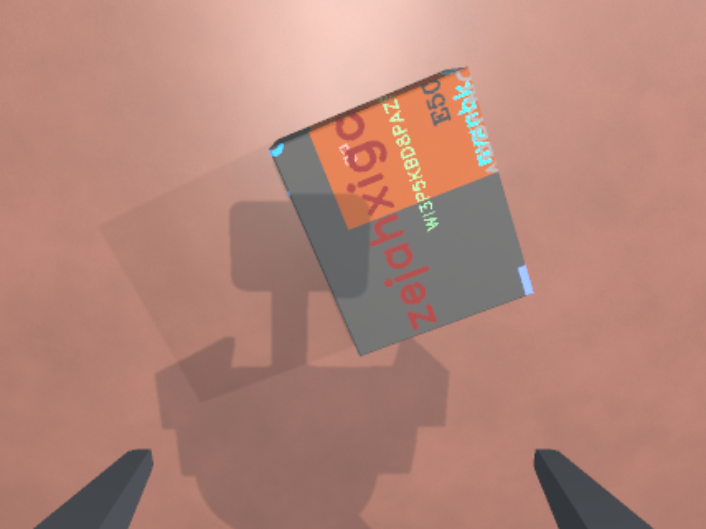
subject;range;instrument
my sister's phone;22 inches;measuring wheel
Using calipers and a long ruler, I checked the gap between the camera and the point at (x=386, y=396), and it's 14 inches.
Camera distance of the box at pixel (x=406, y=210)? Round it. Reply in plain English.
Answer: 10 inches from the camera.
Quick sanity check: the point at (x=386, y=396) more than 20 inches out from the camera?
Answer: nope
